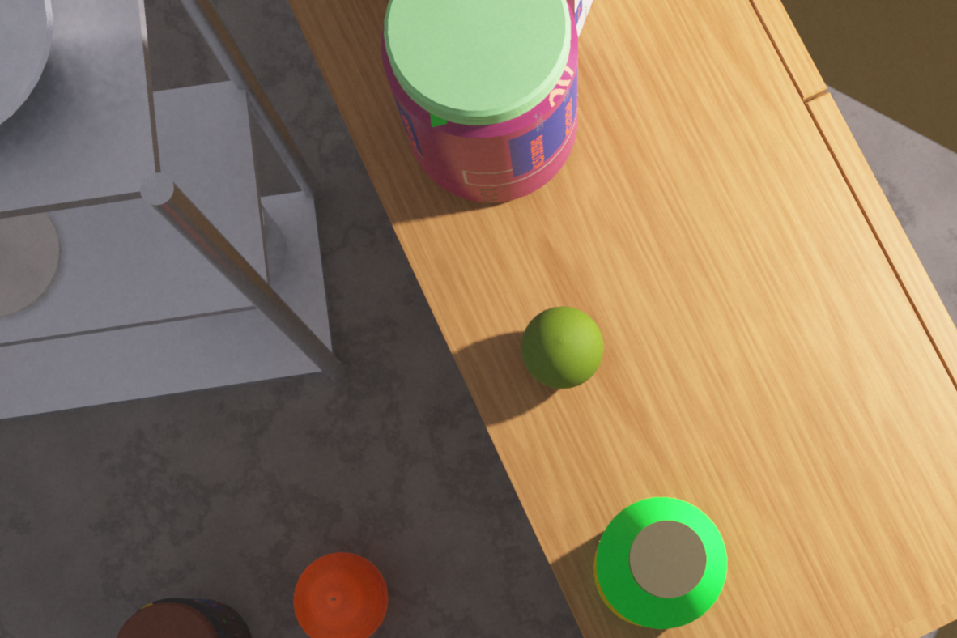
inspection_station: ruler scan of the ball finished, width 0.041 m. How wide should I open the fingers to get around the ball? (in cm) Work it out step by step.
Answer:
Actual span = 4.1 cm (from the question)
So the width is 4.1 cm.
